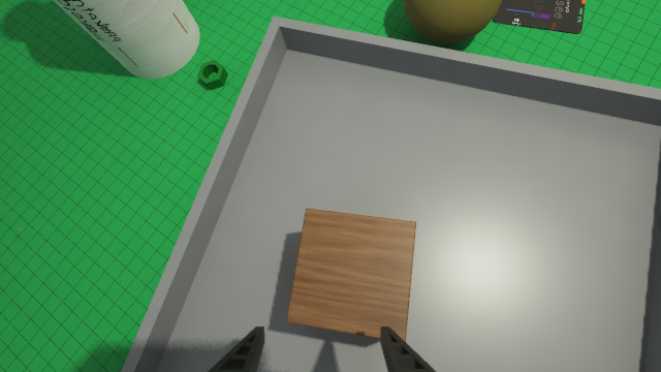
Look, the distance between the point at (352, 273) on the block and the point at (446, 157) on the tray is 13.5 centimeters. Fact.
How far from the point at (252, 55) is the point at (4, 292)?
about 29 centimeters
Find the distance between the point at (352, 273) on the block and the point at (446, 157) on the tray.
13.5 centimeters
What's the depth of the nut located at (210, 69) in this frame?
about 34.4 centimeters
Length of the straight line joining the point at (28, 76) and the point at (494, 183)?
about 44.8 centimeters
